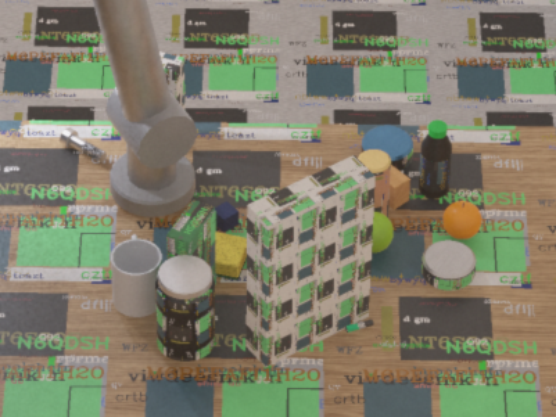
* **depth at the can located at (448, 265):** 467 centimeters
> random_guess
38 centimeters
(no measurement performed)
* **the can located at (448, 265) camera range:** 467 centimeters
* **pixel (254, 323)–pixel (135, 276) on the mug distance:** 20 centimeters
